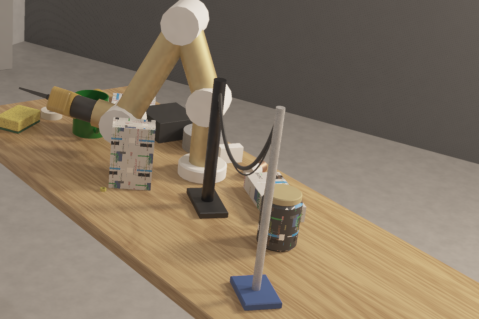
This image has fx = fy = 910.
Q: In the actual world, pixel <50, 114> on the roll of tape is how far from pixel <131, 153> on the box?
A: 0.46 m.
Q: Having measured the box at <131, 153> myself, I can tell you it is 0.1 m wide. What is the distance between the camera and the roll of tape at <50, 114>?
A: 2.51 m.
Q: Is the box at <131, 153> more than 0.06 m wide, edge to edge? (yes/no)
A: Yes.
